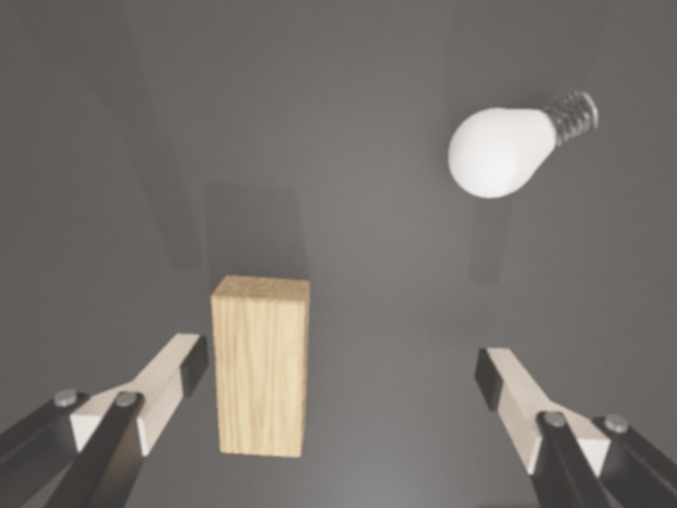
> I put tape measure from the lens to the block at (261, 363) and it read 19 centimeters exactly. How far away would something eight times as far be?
Going by the figure you gave, it's 152 centimeters.
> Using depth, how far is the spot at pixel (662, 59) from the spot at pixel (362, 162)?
I get 12.6 centimeters.
